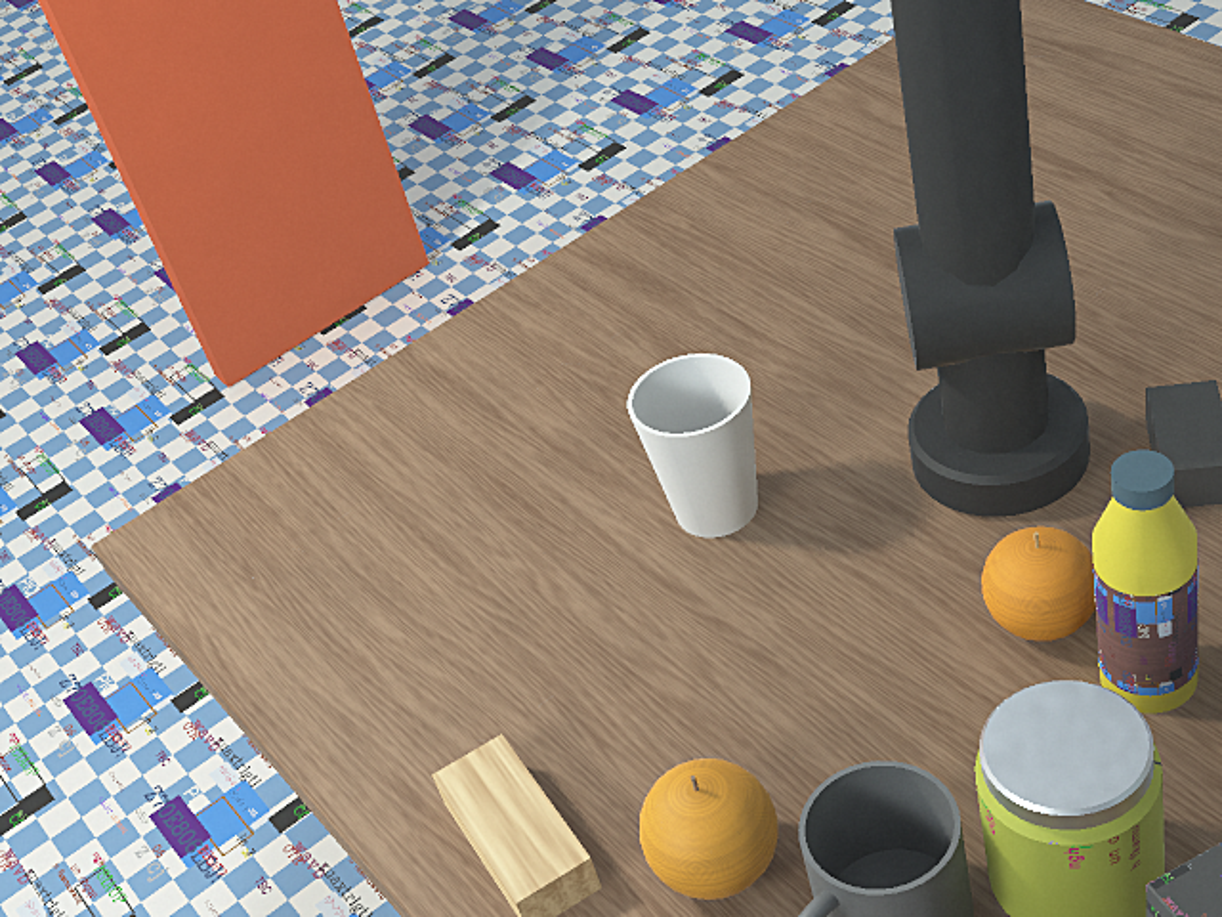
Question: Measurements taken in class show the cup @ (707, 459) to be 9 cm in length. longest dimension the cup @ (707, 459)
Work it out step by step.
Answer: Real size ≈ 9.0 cm, as given
No estimate is needed, so the answer is 9.0 cm.
